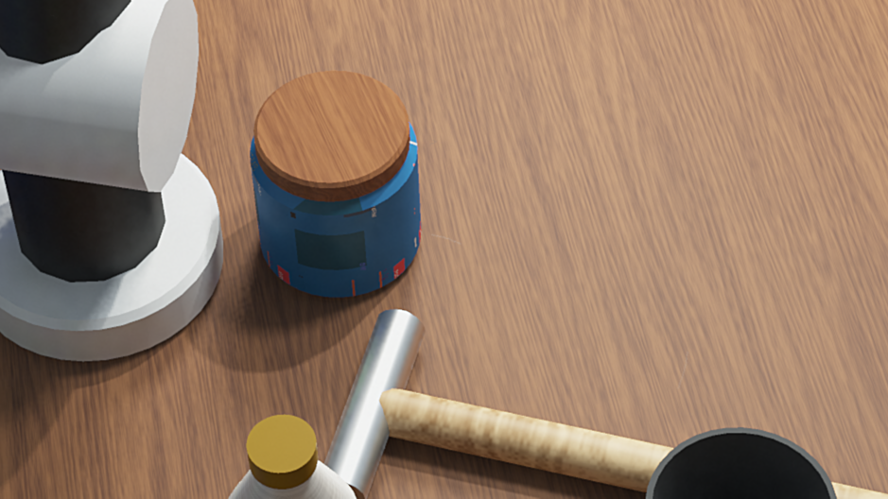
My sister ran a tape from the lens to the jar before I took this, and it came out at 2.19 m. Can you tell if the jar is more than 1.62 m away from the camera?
yes

